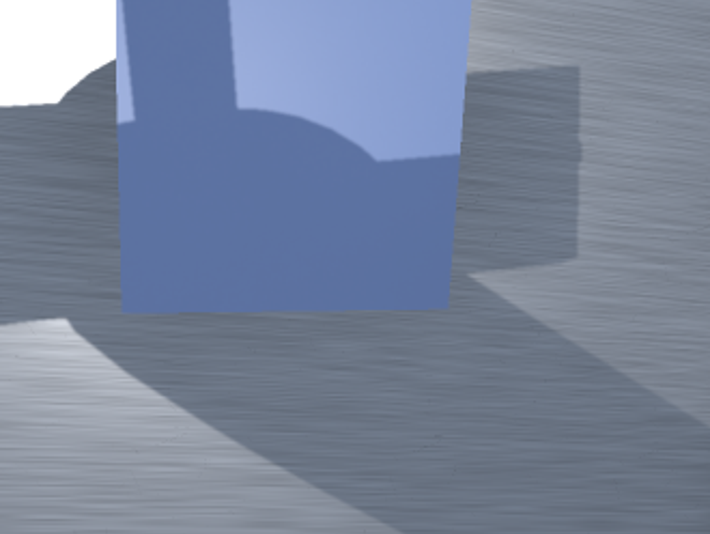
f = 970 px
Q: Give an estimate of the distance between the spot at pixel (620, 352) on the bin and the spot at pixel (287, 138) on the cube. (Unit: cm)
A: 12.3
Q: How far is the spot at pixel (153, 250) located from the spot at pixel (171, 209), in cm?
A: 0.7
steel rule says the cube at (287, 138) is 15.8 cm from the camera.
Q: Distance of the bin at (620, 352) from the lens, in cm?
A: 24.3
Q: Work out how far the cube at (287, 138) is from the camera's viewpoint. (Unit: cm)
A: 15.8
